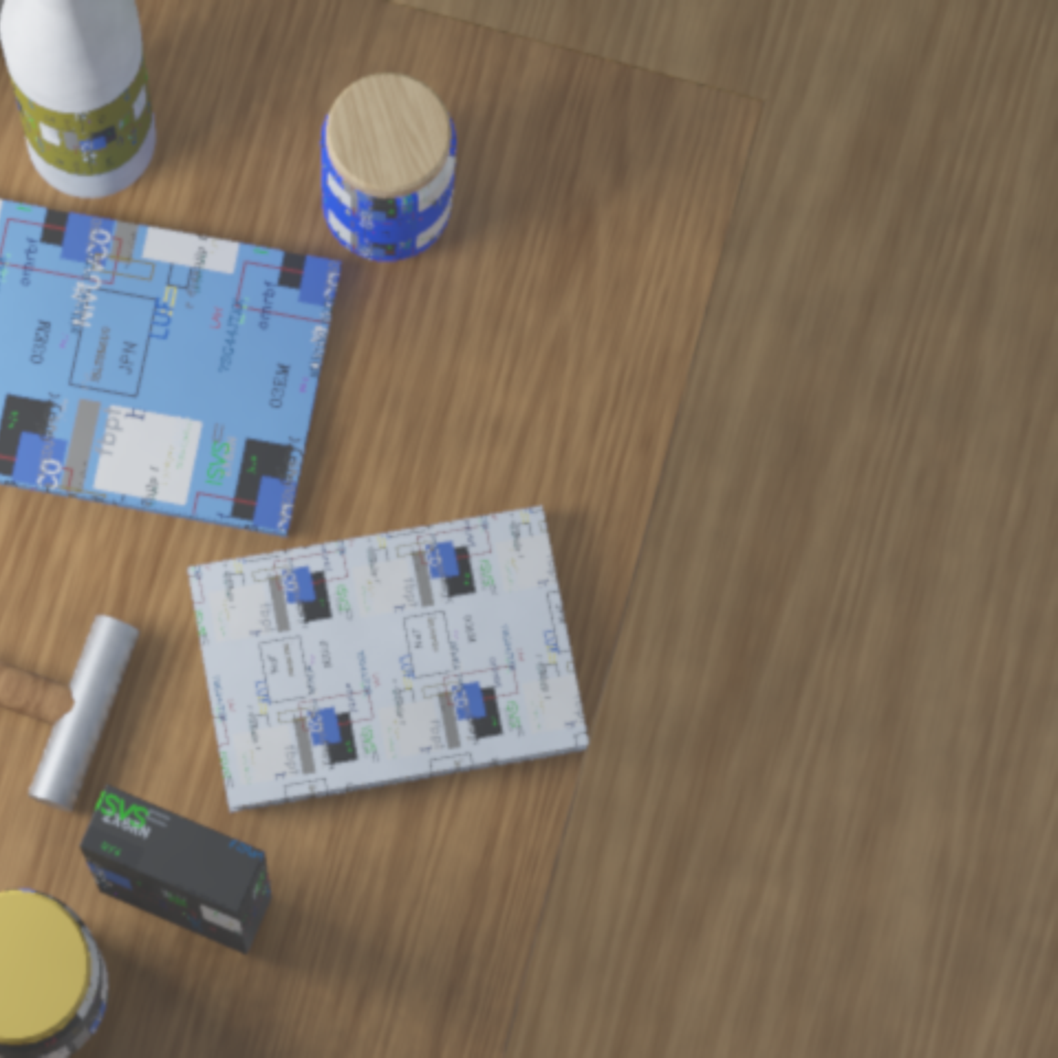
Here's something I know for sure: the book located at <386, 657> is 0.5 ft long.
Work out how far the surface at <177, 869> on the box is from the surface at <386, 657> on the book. approx. 0.6 ft
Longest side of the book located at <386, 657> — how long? 0.5 ft
